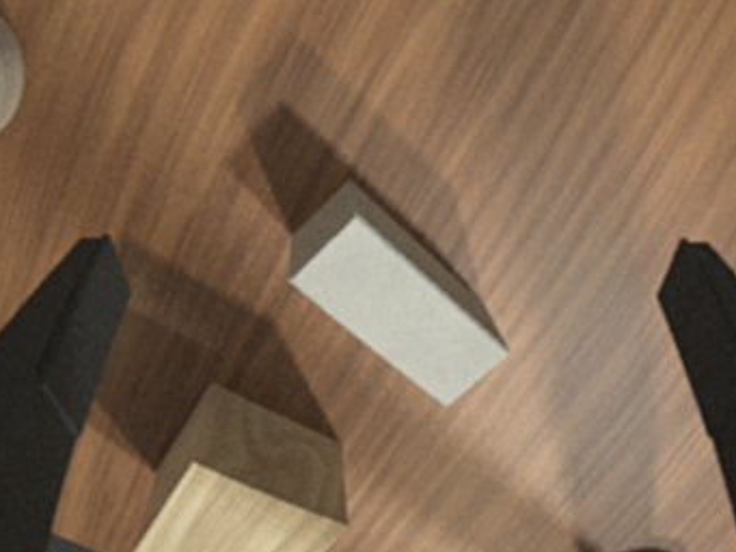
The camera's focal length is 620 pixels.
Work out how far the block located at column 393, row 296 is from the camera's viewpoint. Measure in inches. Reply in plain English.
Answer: That's 6.9 inches.
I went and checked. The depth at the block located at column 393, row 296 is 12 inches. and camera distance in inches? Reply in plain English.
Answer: That's given as 12 inches.
